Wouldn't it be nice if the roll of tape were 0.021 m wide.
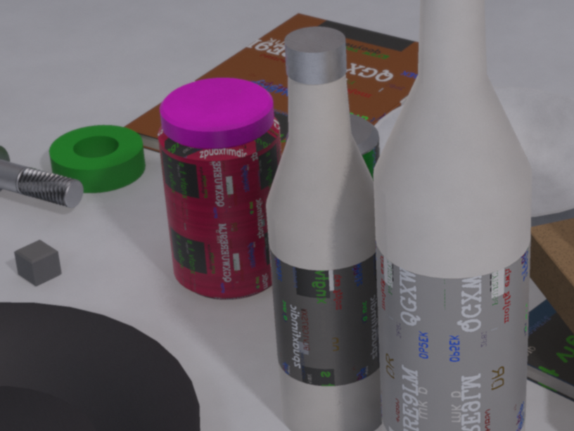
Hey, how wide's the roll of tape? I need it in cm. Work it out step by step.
Distance from the camera ≈ 112.4 cm
Edges: (51, 165), (143, 152)
Span in the image = √((143 − 51)² + (165 − 152)²) = 93 px
Focal length ≈ 1610 px
True span = distance from the camera × span in the image / focal length = 112.4 × 93 / 1610 = 6.5 cm
